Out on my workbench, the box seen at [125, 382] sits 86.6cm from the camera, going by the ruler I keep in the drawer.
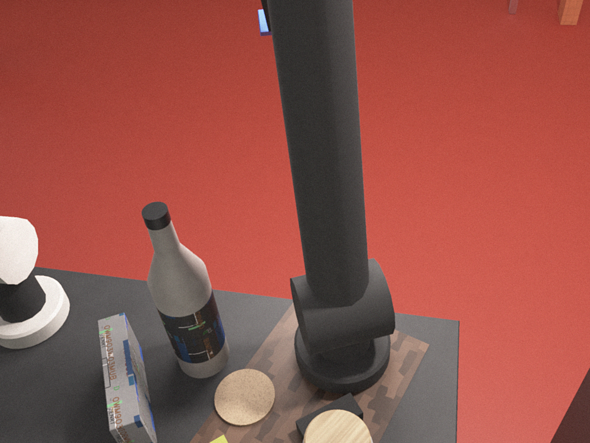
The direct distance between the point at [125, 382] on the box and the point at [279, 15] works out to 57.2cm.
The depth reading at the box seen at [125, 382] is 86.6cm.
